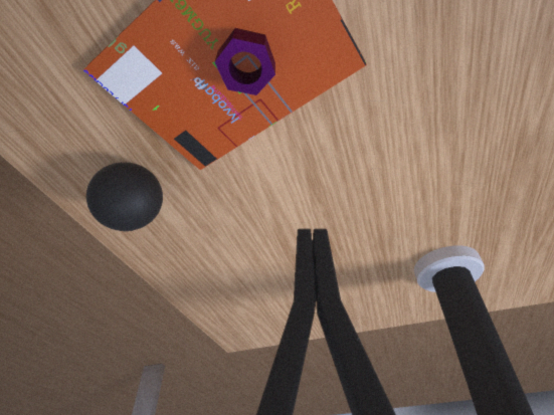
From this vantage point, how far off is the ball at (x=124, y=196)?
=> Roughly 31.3 centimetres
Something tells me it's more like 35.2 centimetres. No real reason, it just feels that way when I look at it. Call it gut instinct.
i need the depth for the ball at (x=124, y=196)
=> Roughly 31.3 centimetres
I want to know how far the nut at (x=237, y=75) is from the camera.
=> Roughly 26.9 centimetres
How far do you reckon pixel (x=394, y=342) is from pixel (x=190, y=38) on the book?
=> Roughly 276.2 centimetres
